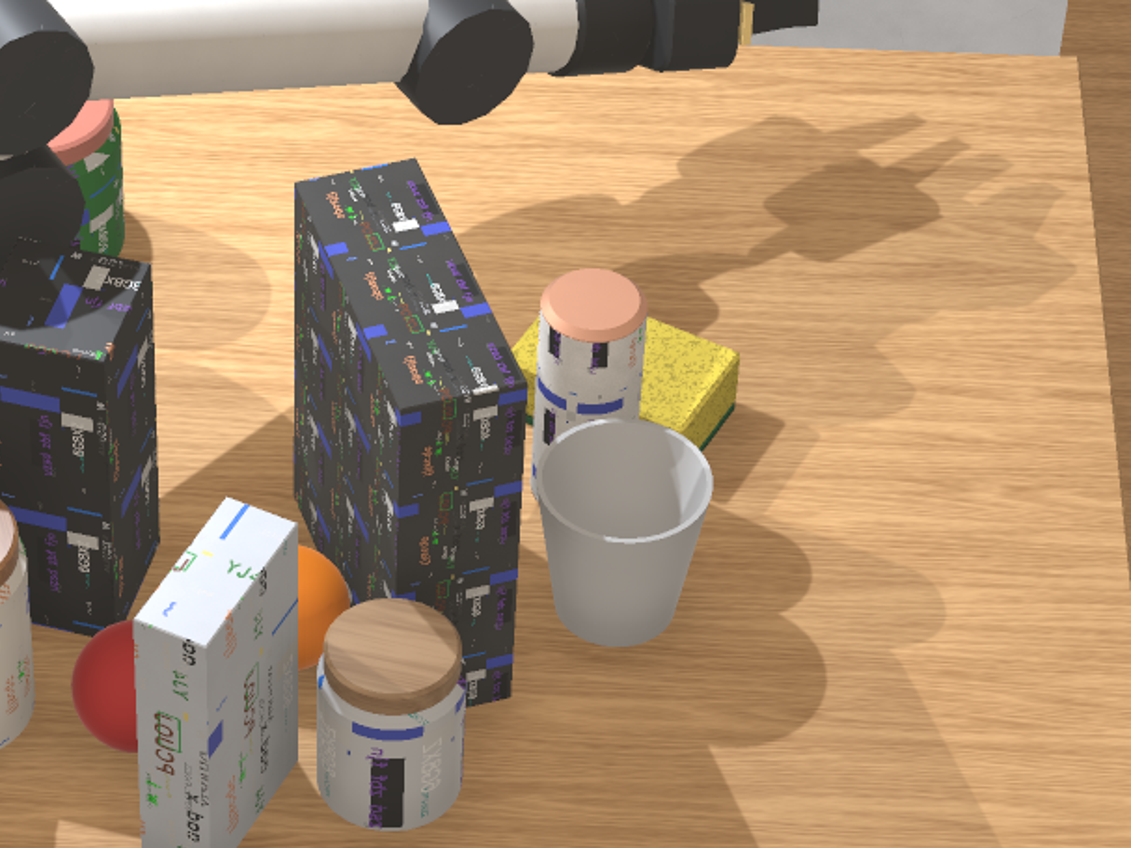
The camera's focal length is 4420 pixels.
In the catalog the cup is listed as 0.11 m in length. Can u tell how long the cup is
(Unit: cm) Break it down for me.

Physical size ~ 11.0 cm (from the question)
There's nothing to calculate: the length is 11.0 cm.
